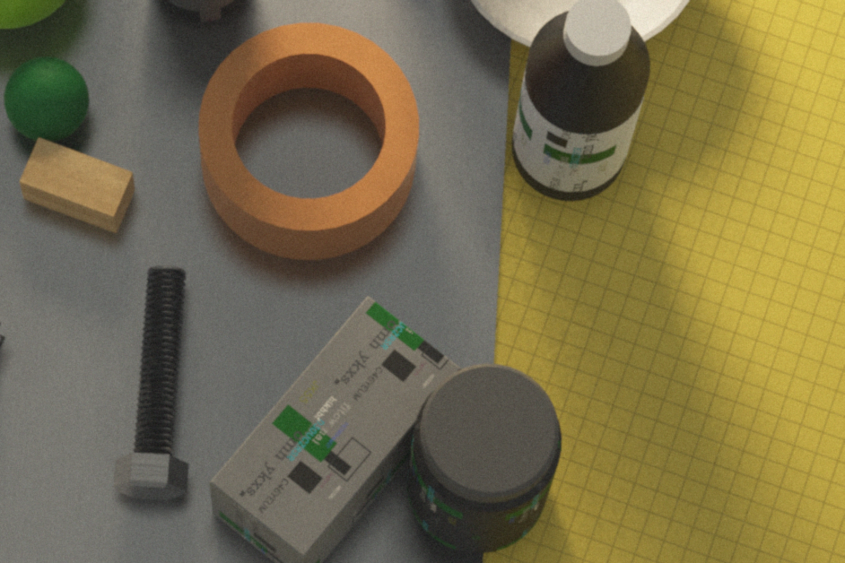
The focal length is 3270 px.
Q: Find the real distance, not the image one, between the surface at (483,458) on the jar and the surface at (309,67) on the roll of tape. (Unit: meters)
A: 0.25m.
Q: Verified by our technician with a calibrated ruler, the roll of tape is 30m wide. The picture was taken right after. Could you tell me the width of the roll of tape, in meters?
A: 30m can't be right. It looks like about 0.11m.
